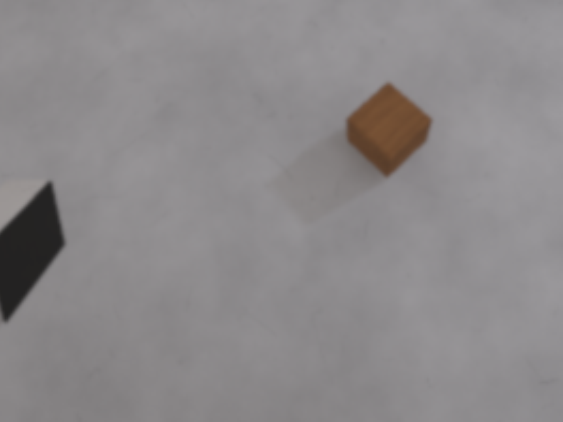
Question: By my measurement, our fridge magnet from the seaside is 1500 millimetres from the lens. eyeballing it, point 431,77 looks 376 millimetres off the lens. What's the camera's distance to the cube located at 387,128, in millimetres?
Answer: about 254 millimetres

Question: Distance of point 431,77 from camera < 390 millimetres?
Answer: yes

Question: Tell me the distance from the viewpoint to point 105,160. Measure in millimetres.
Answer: about 303 millimetres

